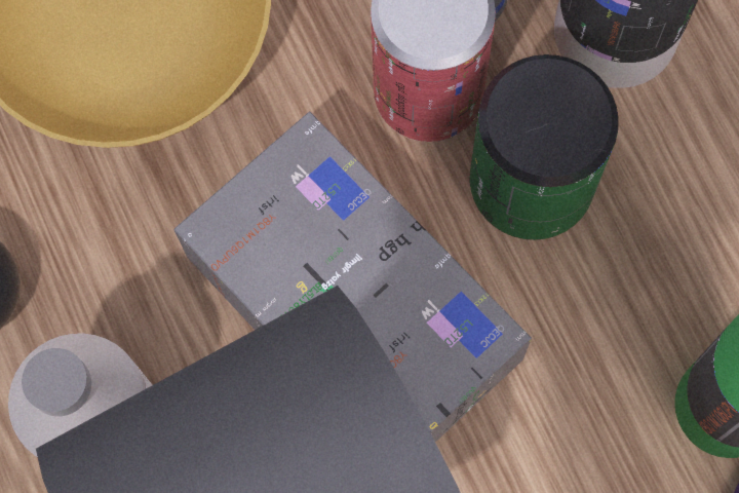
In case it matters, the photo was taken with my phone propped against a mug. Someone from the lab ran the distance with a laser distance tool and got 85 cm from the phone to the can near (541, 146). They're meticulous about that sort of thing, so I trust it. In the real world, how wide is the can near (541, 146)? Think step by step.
Depth = 85.0 cm (as stated)
Edge pixels: (476, 131), (606, 163)
Size in the image = √((606 − 476)² + (163 − 131)²) = 134 px
Focal length ≈ 1580 px
Real size = depth × size in the image ÷ focal length = 85.0 × 134 ÷ 1580 = 7.2 cm
